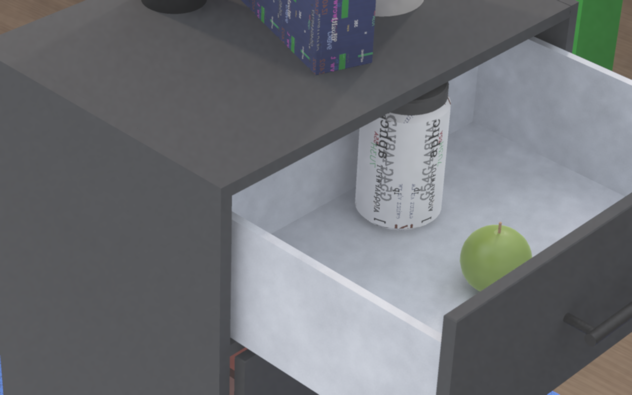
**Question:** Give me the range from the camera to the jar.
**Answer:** 1.52m

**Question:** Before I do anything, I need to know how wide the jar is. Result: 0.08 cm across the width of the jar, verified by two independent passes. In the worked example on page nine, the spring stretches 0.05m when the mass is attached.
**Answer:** 0.08 cm can't be right. It looks like about 0.08m.

